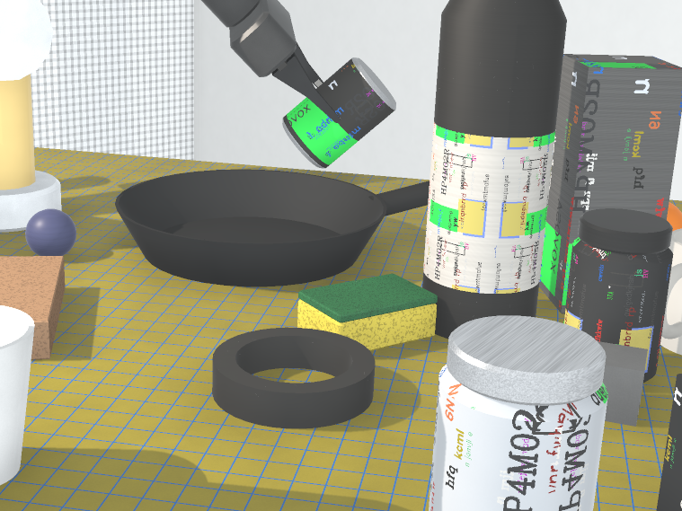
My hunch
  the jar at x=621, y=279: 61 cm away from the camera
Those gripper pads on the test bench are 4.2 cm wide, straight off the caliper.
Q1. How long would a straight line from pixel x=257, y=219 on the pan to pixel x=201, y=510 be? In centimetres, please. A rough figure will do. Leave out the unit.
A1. 53

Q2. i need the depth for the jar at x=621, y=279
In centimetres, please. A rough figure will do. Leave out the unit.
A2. 73

